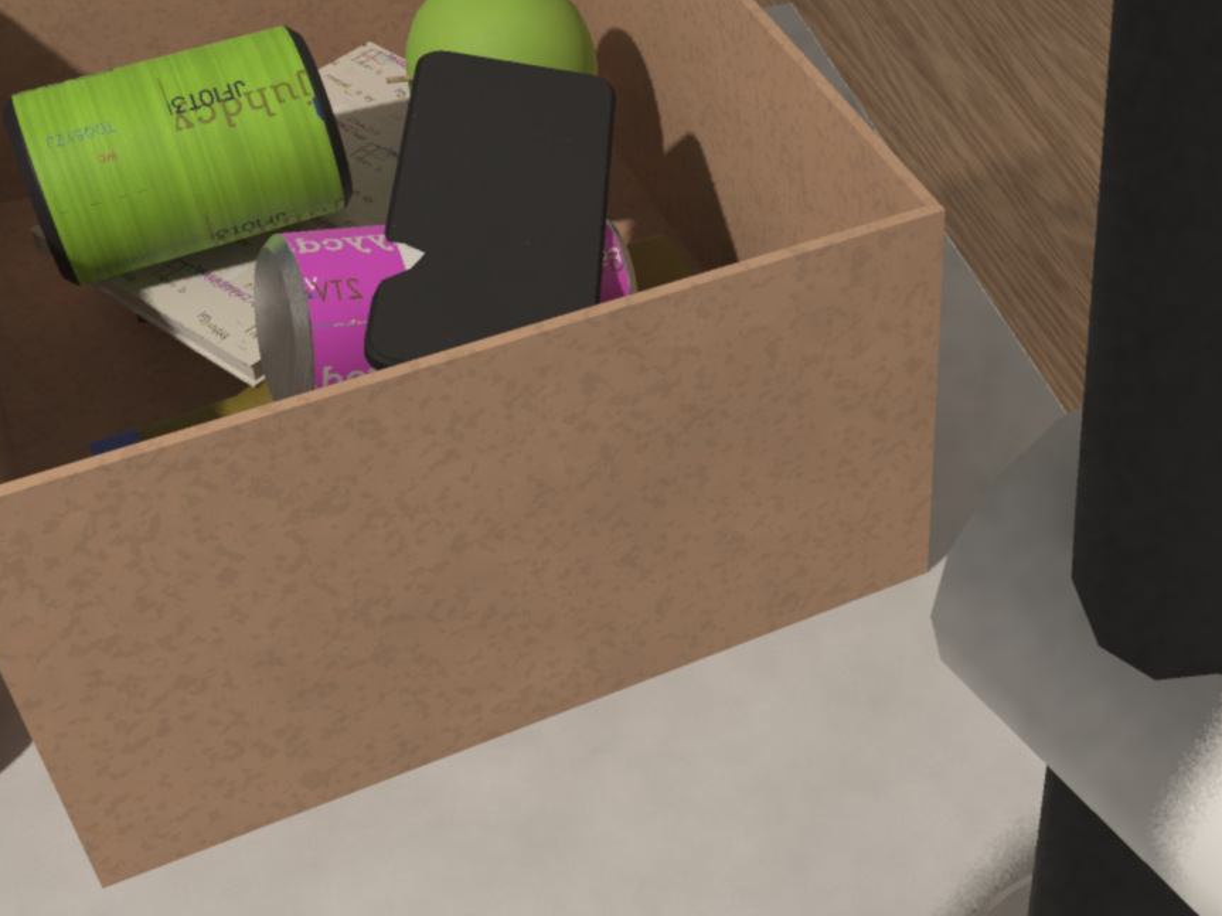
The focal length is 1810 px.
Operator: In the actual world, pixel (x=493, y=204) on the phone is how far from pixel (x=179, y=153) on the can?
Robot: 0.122 meters
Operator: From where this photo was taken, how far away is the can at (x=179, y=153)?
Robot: 0.661 meters
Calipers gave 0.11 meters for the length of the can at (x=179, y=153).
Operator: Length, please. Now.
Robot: 0.11 meters
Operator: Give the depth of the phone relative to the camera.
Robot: 0.65 meters
